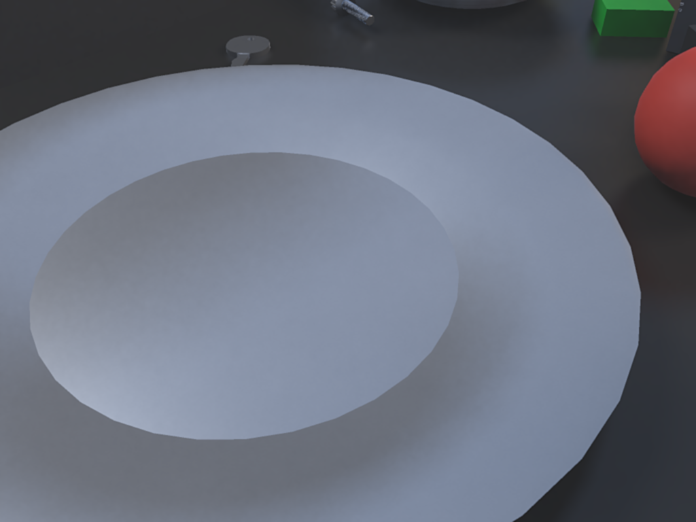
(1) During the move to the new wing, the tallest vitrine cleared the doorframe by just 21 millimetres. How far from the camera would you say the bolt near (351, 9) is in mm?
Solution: 404 millimetres
